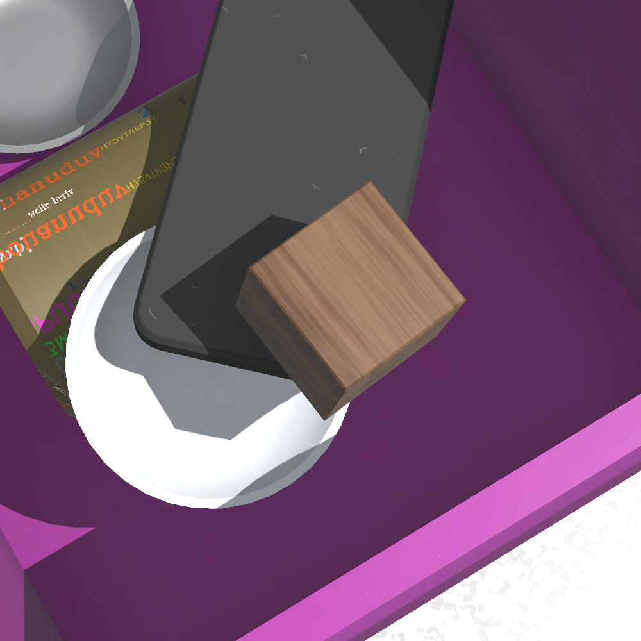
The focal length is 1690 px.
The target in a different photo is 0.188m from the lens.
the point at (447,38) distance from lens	0.646m.
